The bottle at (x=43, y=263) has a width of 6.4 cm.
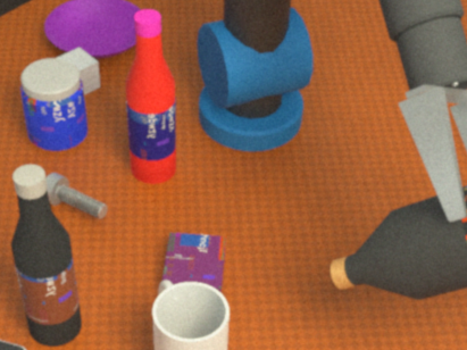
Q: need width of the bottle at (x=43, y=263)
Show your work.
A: Real span: about 6.4 cm (as stated)
Answer: 6.4 cm
